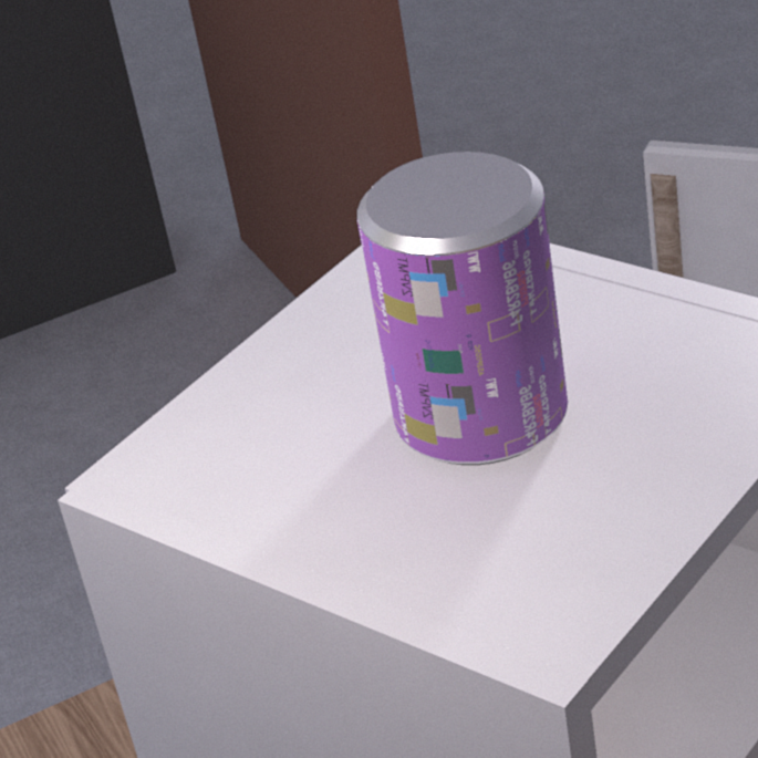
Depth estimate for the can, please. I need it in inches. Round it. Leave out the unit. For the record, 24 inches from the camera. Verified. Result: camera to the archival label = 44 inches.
24
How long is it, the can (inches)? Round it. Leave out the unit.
4
